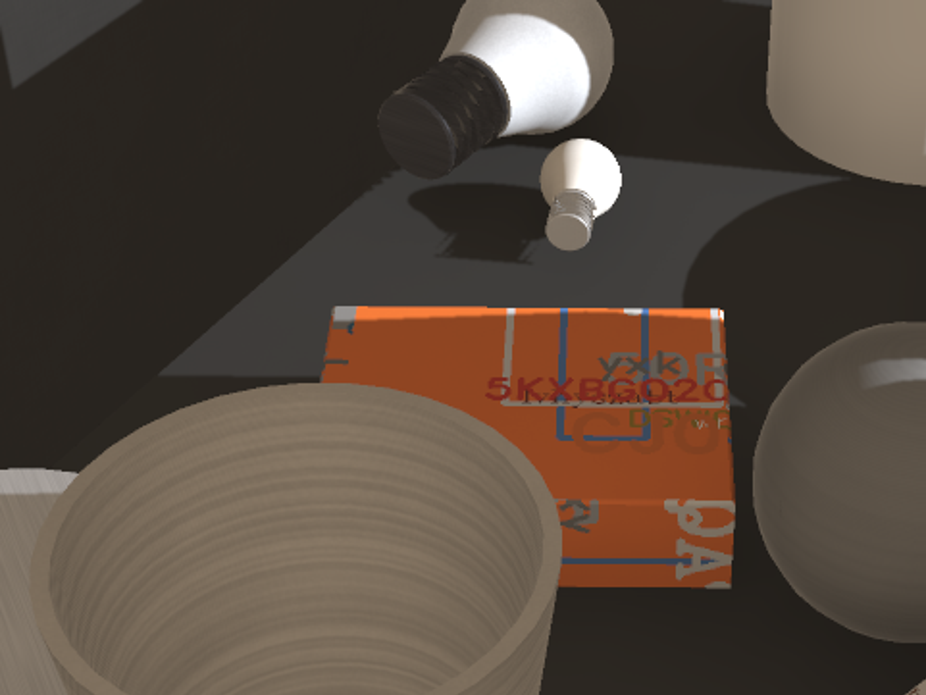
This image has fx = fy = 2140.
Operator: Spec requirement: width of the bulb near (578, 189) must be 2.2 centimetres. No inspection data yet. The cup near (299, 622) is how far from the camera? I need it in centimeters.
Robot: approximately 39.5 centimetres
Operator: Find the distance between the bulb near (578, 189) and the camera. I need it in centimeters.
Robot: approximately 56 centimetres
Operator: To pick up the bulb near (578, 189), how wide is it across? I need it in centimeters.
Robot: approximately 2 centimetres
